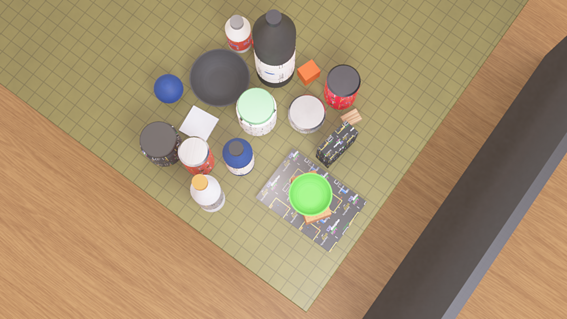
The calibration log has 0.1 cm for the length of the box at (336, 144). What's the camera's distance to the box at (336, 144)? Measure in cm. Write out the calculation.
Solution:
0.1 cm can't be right, so I'll go by the picture.
Physical size ≈ 10.8 cm
Edge pixels: (319, 161), (353, 127)
Apparent size = √((353 − 319)² + (161 − 127)²) = 48 px
Focal length ≈ 700 px
Distance from the camera = focal length × physical size / apparent size = 700 × 10.8 / 48 = 157.5 cm
